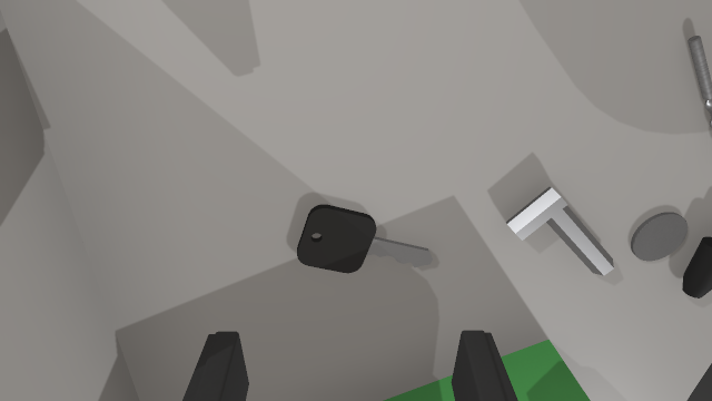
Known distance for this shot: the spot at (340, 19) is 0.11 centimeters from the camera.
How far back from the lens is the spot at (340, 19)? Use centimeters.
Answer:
Roughly 13 centimeters. The 0.11 centimeters figure must have the wrong number or unit.
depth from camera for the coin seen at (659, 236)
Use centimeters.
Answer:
approximately 18.5 centimeters
